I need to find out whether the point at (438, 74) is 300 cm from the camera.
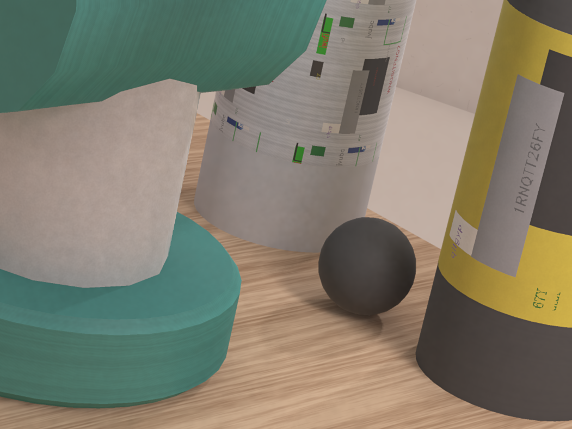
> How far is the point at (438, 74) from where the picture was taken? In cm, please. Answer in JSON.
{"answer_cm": 406.5}
